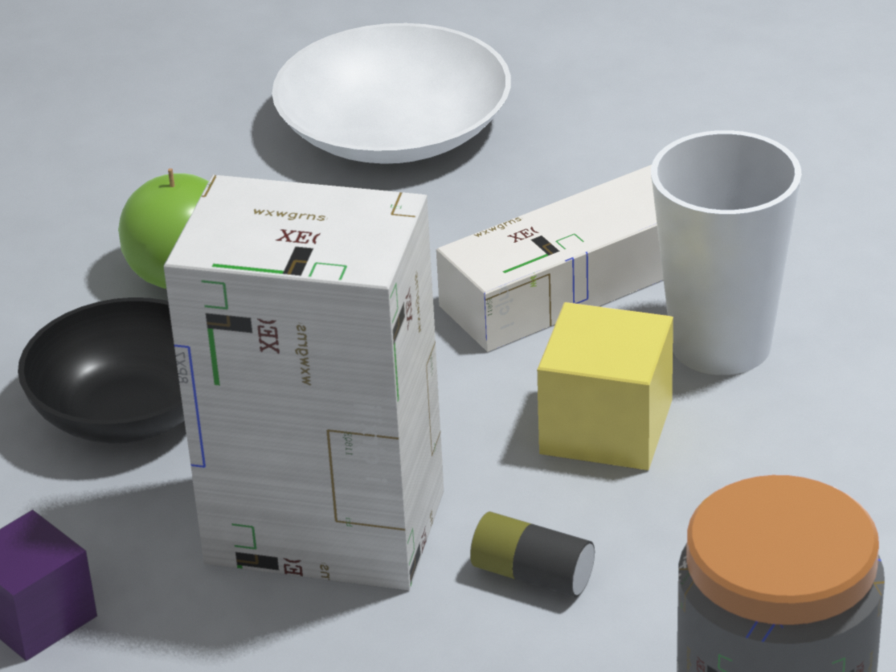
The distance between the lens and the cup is 120.3 cm.
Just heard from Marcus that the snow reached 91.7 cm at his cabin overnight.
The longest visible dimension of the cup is 11.8 cm.
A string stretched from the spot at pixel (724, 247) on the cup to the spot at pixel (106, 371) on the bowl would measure 31.5 cm.
